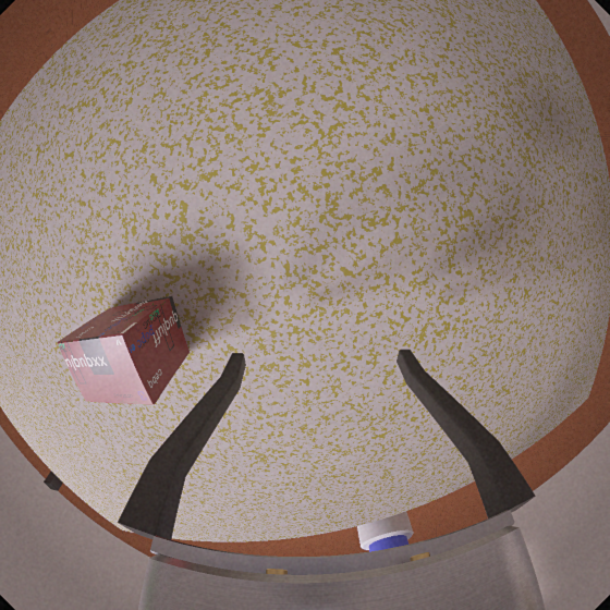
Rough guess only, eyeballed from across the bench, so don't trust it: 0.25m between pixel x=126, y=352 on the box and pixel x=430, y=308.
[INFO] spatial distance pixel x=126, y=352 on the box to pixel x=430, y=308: 0.19m
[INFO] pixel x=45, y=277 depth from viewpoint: 0.15m
